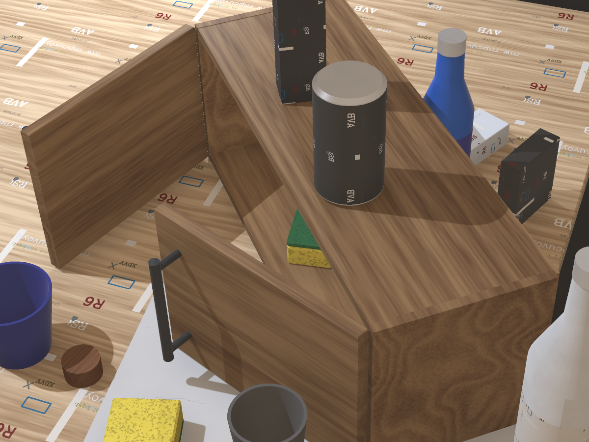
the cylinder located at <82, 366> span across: 3.9 centimetres
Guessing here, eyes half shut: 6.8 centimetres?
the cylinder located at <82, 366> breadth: 3.9 centimetres
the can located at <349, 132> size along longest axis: 13.3 centimetres
